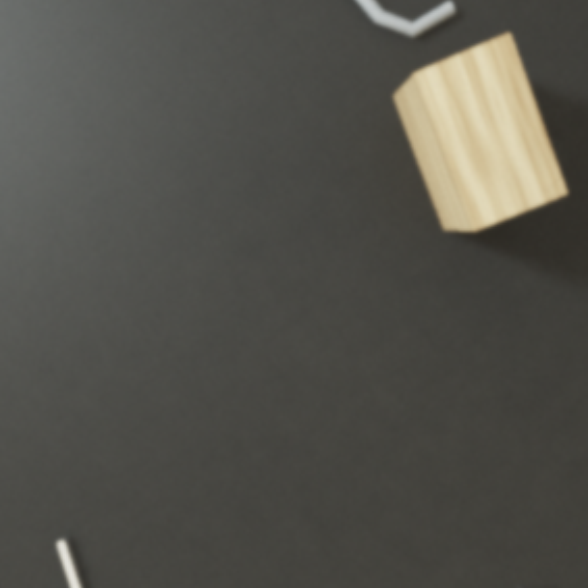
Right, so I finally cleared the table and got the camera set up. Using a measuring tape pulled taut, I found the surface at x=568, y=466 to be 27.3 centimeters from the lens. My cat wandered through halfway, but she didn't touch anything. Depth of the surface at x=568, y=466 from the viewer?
27.3 centimeters.
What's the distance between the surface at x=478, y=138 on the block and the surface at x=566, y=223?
6 centimeters.
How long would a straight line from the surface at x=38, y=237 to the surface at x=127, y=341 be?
4.6 centimeters.
